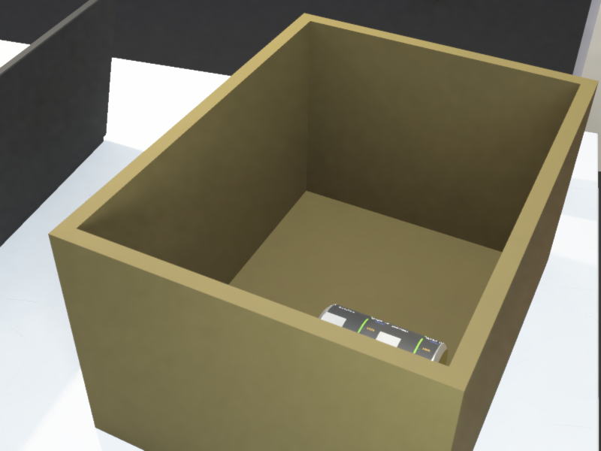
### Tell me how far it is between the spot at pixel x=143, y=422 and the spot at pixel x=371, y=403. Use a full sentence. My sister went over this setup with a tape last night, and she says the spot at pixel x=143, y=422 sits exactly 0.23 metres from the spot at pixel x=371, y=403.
In the real scene, the spot at pixel x=143, y=422 and the spot at pixel x=371, y=403 are separated by 0.23 metres, point to point.

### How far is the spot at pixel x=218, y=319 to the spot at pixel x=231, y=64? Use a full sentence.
The direct distance between the spot at pixel x=218, y=319 and the spot at pixel x=231, y=64 works out to 2.074 metres.

